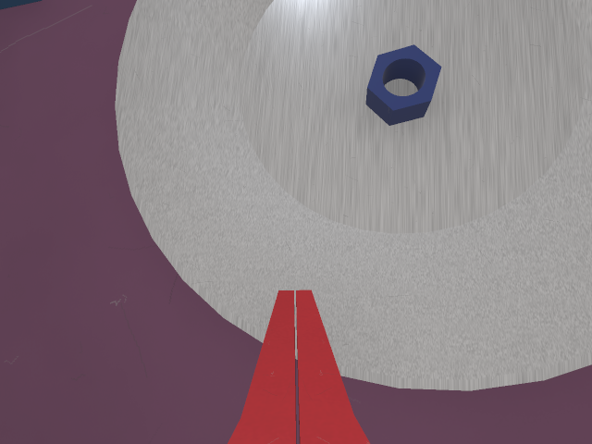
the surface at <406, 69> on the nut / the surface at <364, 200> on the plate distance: 6 cm.
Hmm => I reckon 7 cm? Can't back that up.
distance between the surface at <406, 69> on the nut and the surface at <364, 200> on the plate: 6 cm.
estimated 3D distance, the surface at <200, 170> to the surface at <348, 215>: 7 cm.
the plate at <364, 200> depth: 13 cm.
